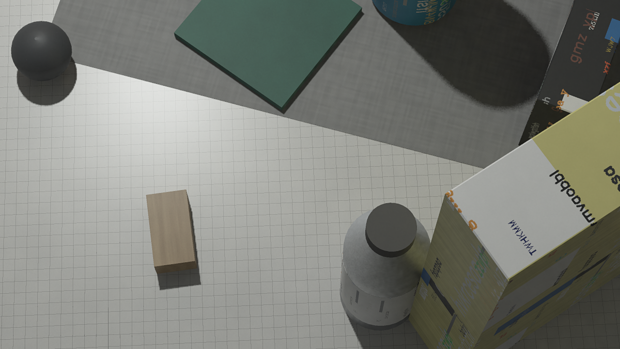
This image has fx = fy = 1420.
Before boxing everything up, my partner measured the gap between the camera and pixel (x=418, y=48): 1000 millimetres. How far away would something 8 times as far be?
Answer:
8000 millimetres
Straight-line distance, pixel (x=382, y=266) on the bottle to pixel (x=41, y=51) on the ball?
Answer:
294 millimetres
